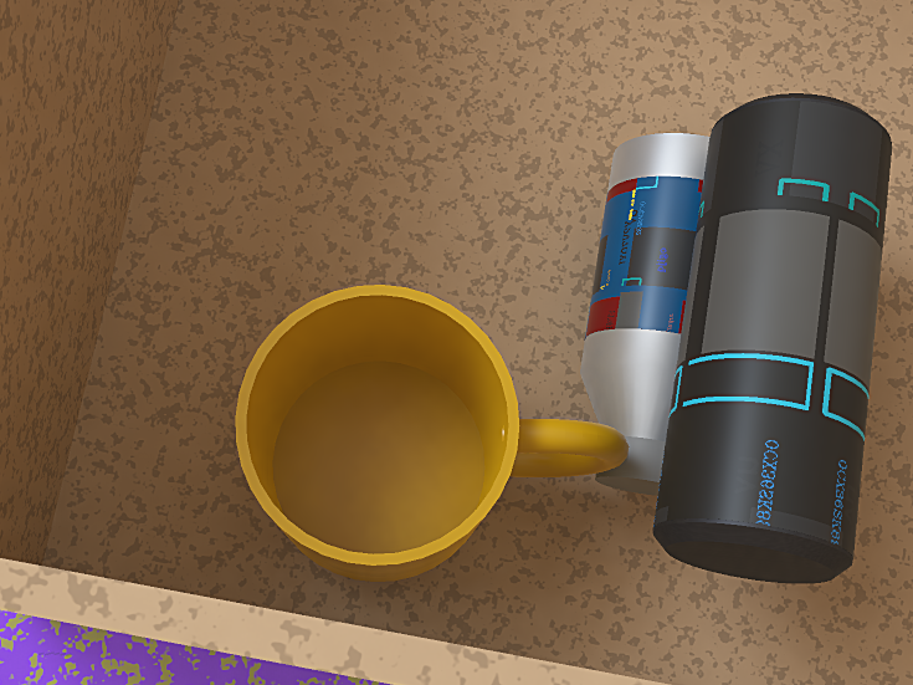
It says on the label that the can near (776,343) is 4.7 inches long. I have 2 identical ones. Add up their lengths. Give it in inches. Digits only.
9.4
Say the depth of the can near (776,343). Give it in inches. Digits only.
11.8
